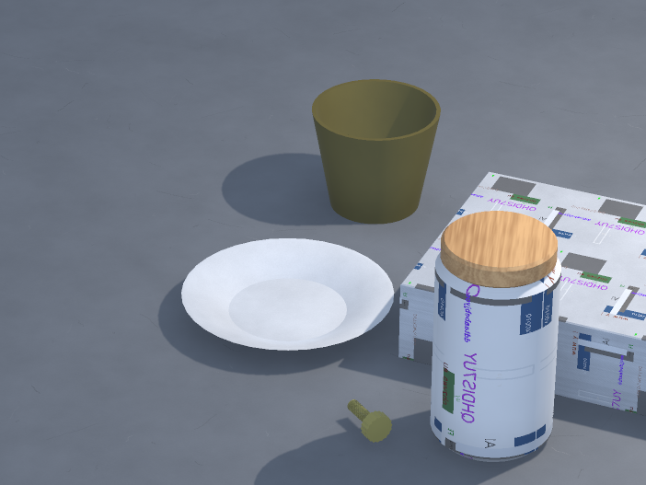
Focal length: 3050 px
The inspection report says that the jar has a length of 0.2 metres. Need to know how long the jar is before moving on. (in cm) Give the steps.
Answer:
Actual size ≈ 20.0 cm, as given
Answer: 20.0 cm
